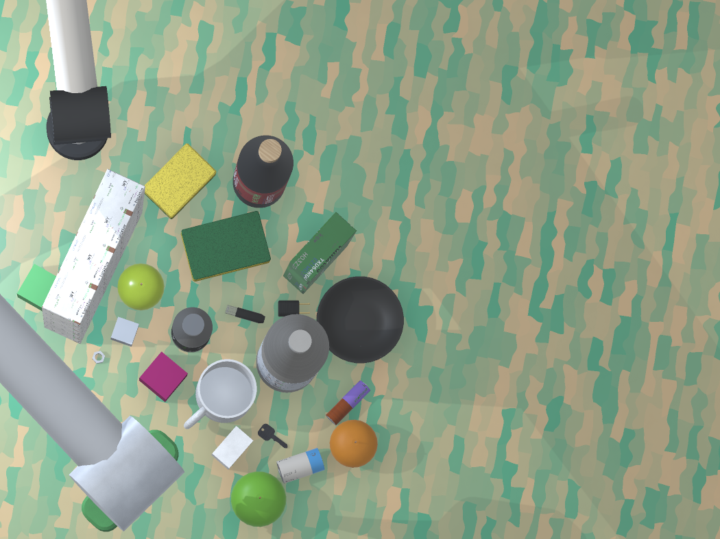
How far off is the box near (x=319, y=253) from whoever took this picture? Depth: 4.73 metres.
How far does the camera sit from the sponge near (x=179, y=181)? Approximately 4.88 metres.
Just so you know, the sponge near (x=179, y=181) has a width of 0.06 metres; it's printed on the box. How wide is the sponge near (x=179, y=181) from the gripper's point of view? 0.06 metres, going by the figure you gave.
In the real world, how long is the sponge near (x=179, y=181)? 0.09 metres.
